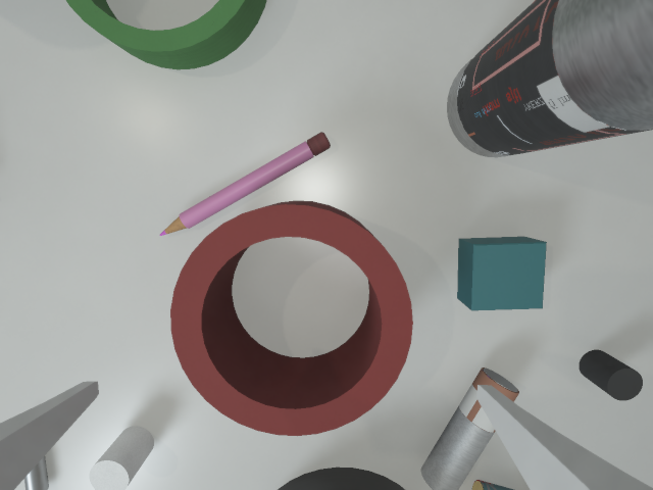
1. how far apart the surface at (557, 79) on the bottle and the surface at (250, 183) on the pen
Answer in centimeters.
13.1 cm.
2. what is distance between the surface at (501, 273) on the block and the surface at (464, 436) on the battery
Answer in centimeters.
9 cm.
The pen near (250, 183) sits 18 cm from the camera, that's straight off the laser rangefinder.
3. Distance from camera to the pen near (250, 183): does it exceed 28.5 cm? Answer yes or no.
No.
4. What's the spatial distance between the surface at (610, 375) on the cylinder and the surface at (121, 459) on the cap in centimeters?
25.7 cm.
